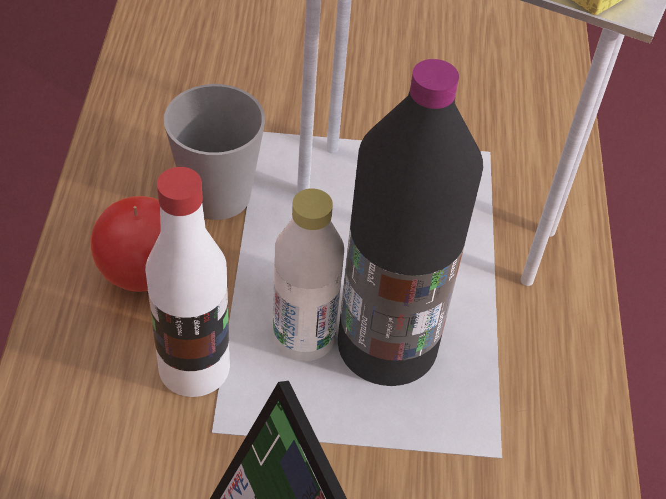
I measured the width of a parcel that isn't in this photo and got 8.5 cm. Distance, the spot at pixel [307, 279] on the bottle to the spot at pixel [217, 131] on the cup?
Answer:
24.5 cm
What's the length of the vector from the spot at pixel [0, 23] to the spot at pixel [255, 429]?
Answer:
169.3 cm
